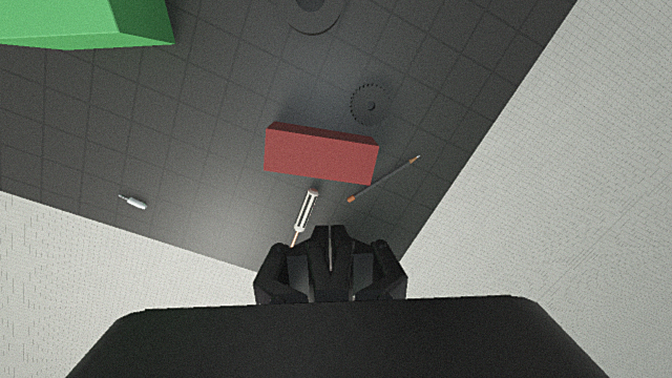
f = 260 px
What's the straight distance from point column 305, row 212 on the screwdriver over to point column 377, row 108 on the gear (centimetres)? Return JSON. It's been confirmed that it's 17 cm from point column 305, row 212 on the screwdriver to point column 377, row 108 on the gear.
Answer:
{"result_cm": 17}
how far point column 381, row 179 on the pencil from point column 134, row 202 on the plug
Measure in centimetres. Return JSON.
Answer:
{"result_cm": 35}
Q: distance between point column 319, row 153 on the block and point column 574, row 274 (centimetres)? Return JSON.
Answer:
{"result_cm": 171}
